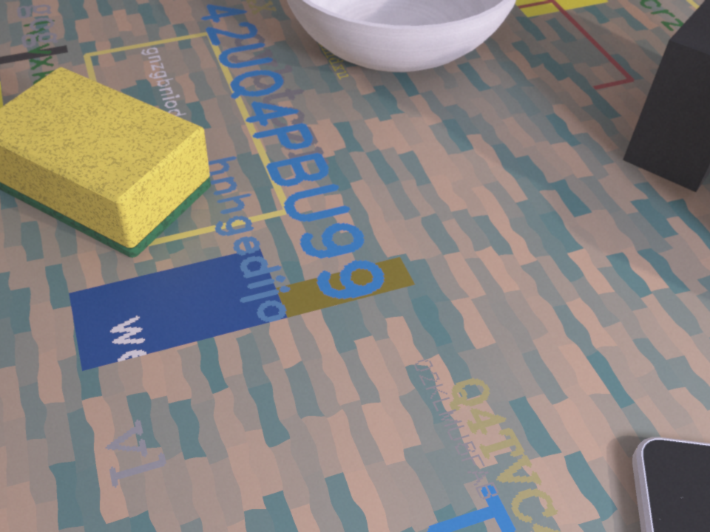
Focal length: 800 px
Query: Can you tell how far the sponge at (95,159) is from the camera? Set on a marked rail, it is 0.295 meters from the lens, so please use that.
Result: 0.295 meters.
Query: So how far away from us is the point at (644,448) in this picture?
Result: 0.253 meters.
